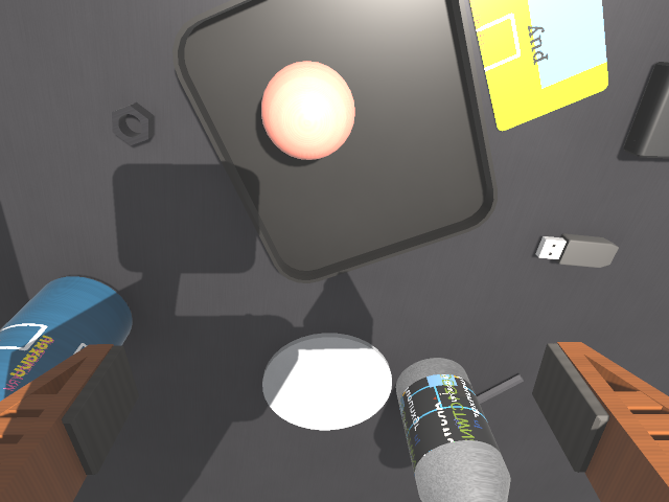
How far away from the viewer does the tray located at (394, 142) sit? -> The camera sees the tray located at (394, 142) at a depth of 21 centimetres.
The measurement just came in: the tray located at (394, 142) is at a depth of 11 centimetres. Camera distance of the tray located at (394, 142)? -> Seen from the camera, the tray located at (394, 142) lies at a depth of 11 centimetres.
